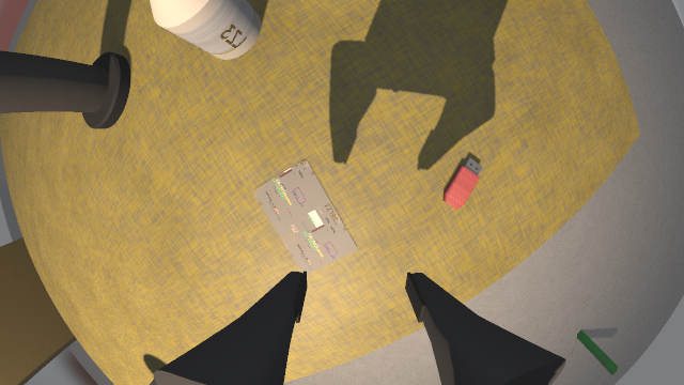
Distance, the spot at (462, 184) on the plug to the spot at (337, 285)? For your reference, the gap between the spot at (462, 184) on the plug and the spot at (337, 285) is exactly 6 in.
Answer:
That's given as 6 in.
